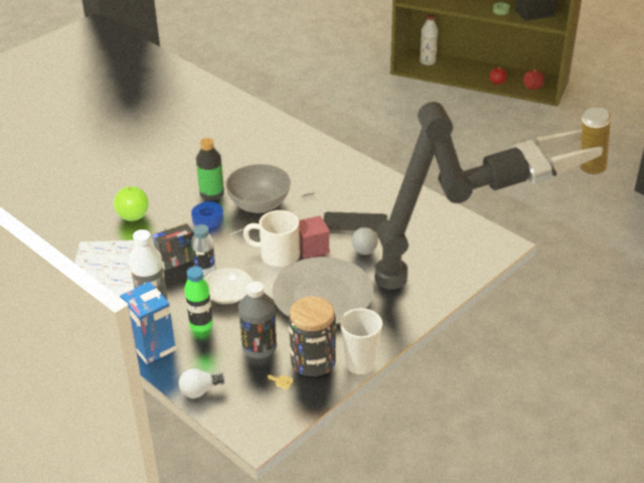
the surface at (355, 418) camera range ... 2.72 metres
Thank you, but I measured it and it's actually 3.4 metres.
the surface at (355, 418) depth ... 3.4 metres
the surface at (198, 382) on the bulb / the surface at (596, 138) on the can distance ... 1.11 metres
